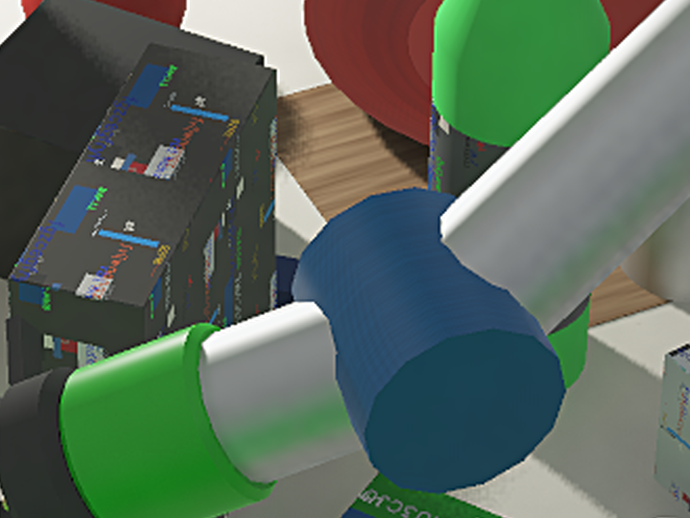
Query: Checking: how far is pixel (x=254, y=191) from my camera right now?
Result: Close to 160.8 centimeters.
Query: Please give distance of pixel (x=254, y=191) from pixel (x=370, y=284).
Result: Around 40.4 centimeters, point to point.
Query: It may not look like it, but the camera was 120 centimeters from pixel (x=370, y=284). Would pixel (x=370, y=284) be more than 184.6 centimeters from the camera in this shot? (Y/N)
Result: N
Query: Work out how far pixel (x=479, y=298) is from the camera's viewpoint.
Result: The depth is 118.7 centimeters.
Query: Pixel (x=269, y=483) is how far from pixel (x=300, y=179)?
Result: 61.1 centimeters
